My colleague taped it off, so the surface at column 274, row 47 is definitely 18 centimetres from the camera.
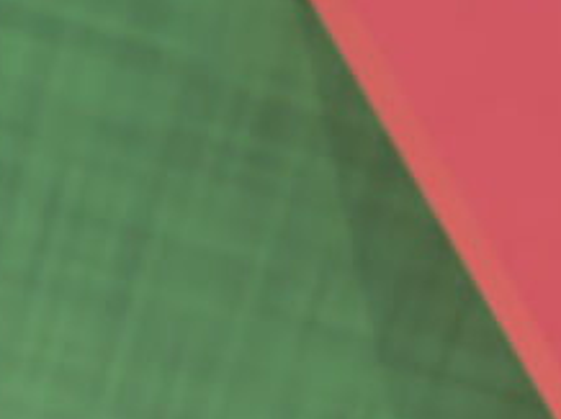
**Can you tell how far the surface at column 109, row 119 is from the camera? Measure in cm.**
The camera is 18 centimetres from the surface at column 109, row 119.

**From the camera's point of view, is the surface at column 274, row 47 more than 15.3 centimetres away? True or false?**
True.

